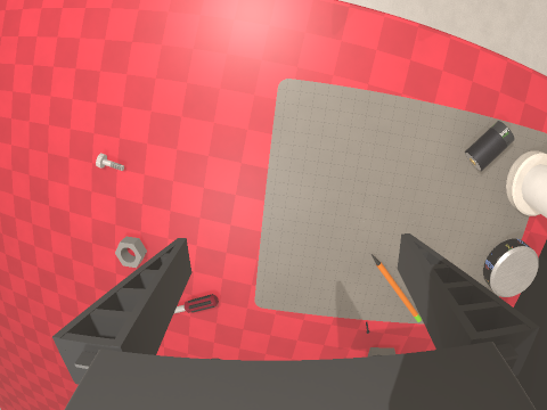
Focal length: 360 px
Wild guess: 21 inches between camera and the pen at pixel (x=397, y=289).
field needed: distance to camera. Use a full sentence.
Relative to the camera, the pen at pixel (x=397, y=289) sits at a depth of 18.5 inches.
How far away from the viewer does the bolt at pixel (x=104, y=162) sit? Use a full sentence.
Seen from the camera, the bolt at pixel (x=104, y=162) lies at a depth of 17.4 inches.
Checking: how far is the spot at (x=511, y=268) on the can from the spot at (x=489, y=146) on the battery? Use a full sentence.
A straight line from the spot at (x=511, y=268) on the can to the spot at (x=489, y=146) on the battery would be 7.1 inches long.
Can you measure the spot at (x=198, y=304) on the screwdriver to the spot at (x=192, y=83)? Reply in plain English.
Straight-line distance, the spot at (x=198, y=304) on the screwdriver to the spot at (x=192, y=83): 12 inches.
